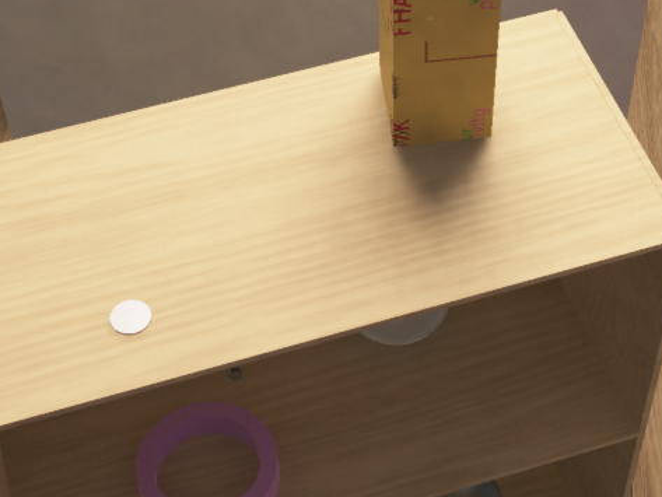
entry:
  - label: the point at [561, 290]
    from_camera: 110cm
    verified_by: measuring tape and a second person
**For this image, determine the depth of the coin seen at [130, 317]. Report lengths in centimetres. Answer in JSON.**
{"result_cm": 83.4}

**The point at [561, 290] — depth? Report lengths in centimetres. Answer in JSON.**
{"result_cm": 110}

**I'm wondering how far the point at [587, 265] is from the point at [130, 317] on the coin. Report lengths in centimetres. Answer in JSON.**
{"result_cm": 25.4}

